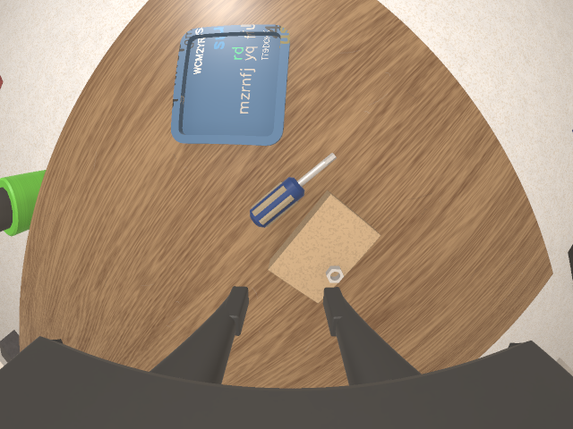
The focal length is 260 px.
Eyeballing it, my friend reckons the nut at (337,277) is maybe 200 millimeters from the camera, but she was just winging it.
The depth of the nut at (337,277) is 208 millimeters.
